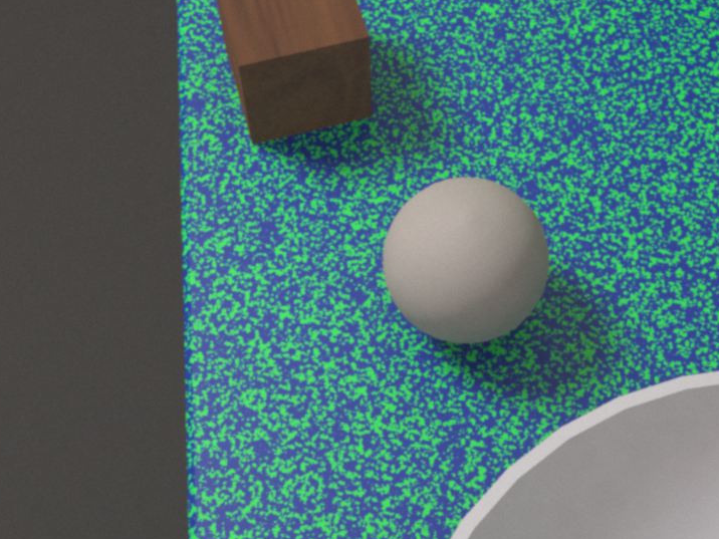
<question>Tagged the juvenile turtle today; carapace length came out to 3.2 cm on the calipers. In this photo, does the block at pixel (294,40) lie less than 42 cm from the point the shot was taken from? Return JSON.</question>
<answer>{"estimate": true}</answer>
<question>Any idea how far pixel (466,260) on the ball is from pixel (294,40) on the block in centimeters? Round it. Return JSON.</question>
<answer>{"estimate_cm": 8}</answer>
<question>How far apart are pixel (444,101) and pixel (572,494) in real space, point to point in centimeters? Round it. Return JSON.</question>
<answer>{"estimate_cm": 13}</answer>
